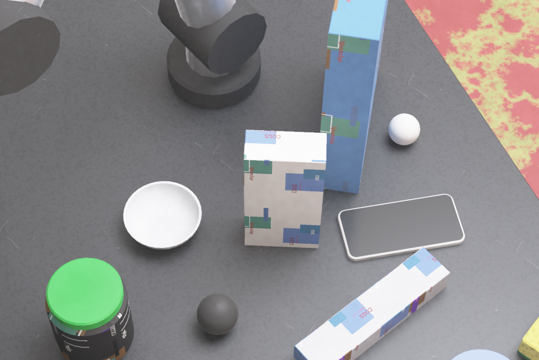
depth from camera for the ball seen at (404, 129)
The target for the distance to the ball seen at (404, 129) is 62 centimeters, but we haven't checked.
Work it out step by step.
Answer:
Real size ≈ 3.9 cm
Edge pixels: (390, 136), (418, 122)
Size in pixels = √((418 - 390)² + (136 - 122)²) = 31 px
Focal length ≈ 1200 px
Distance = focal length × real size / size in pixels = 1200 × 3.9 / 31 = 151.0 cm
